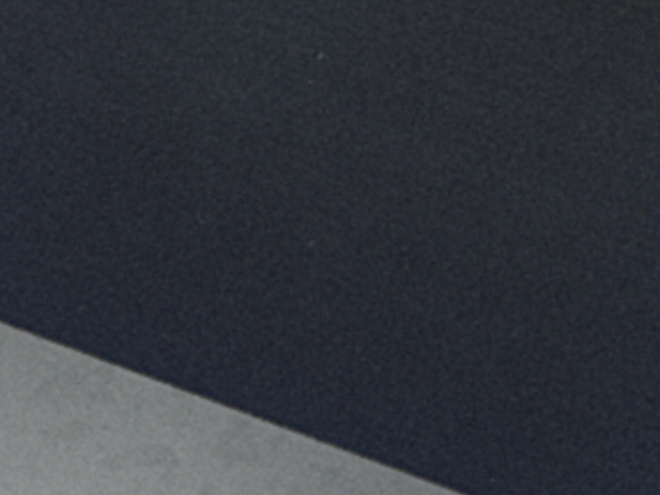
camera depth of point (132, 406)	25.9cm
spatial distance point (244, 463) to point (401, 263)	18.6cm
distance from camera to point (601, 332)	43.4cm
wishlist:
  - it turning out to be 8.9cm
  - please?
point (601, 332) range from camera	43.4cm
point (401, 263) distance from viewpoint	42.9cm
